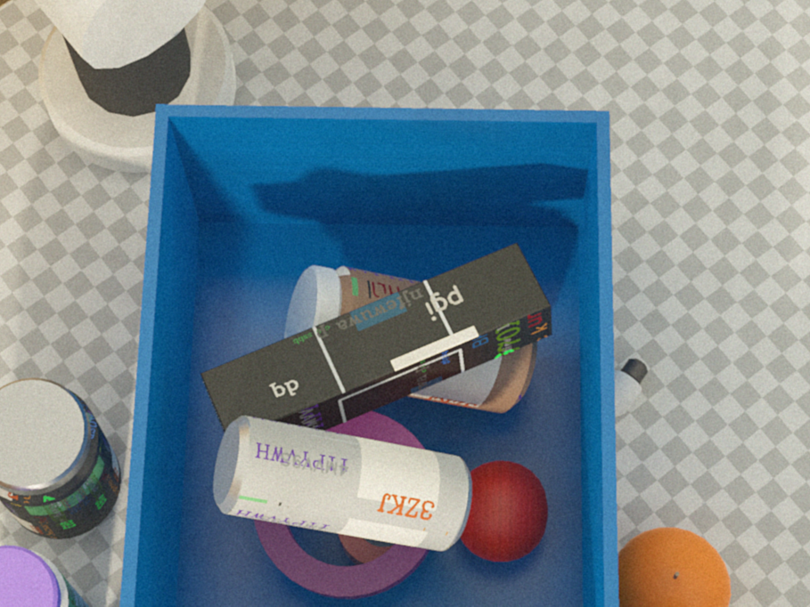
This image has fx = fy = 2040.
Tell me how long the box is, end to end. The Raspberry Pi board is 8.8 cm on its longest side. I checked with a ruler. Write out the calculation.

Depth ≈ 114.2 cm
Opposite edges: (218, 420), (540, 287)
Apparent span = √((540 - 218)² + (420 - 287)²) = 348 px
True span = depth × apparent span / focal length = 114.2 × 348 / 2040 = 19.5 cm
